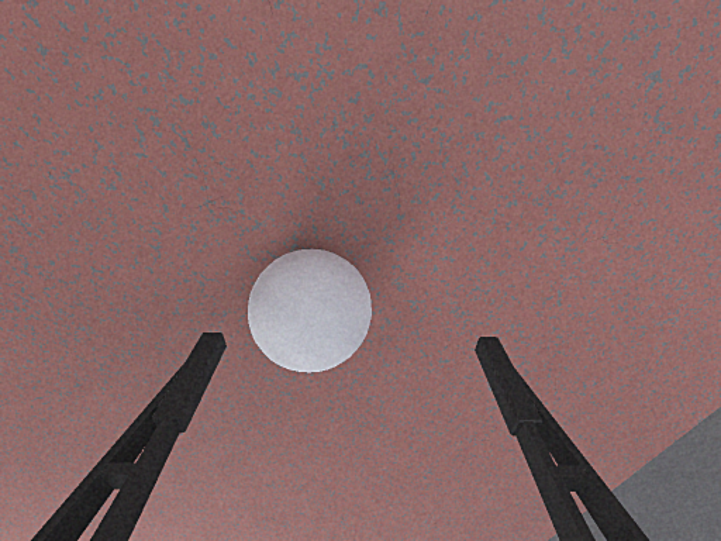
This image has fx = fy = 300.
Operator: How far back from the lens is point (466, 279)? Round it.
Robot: 18 centimeters
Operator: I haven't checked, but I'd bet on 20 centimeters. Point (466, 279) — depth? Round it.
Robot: 18 centimeters
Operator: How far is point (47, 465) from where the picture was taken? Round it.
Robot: 30 centimeters
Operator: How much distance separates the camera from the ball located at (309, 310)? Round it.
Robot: 12 centimeters
